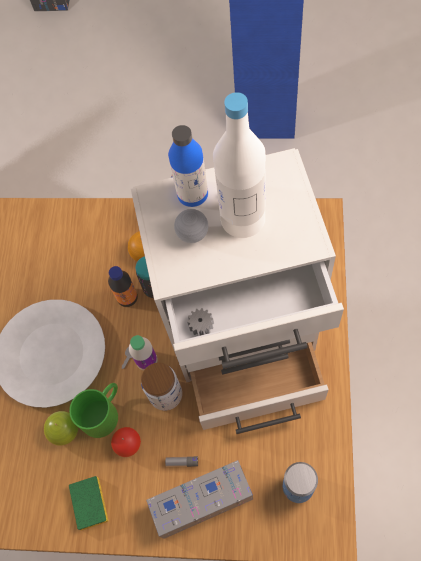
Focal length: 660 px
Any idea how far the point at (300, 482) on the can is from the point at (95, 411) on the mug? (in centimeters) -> Approx. 49.3 cm
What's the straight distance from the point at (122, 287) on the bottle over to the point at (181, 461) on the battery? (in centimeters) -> Approx. 40.8 cm
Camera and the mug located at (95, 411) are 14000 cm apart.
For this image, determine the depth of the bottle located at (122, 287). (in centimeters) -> Approx. 151.1 cm
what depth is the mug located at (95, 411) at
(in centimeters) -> It looks closer to 150 cm, so I'd double-check that 14000 cm.
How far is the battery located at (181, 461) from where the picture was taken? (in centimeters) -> Approx. 142.3 cm
